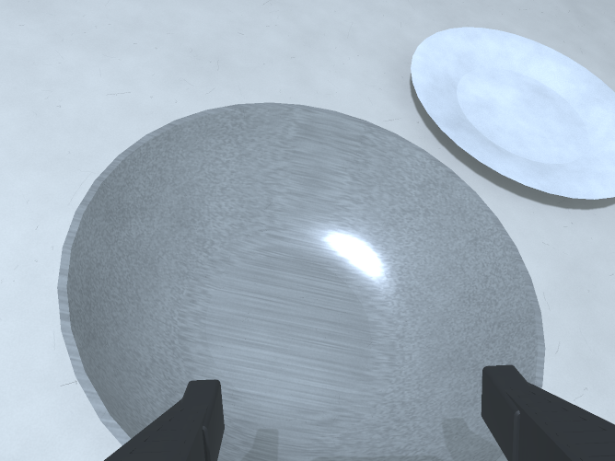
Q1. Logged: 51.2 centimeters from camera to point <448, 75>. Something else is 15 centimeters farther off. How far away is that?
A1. Going by the figure you gave, it's 66.2 centimeters.

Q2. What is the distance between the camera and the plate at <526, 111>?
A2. Depth: 51.4 centimeters.

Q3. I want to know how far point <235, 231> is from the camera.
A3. 34.2 centimeters.

